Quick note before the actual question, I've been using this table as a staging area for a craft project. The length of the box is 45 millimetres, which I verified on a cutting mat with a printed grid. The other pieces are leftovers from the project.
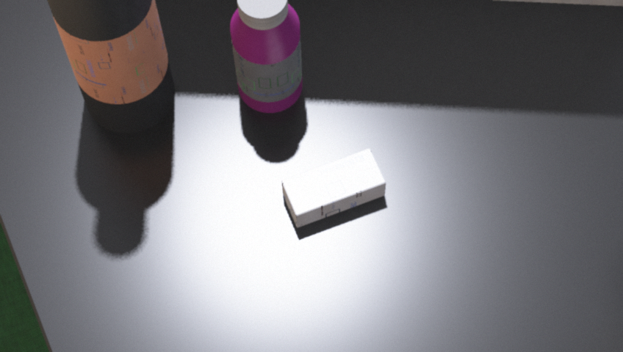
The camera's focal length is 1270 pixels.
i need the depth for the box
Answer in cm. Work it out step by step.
True size = 4.5 cm, as given
Edges: (287, 204), (380, 170)
Size in the image = √((380 - 287)² + (204 - 170)²) = 99 px
Depth = focal length · true size / size in the image = 1270 · 4.5 / 99 = 57.7 cm
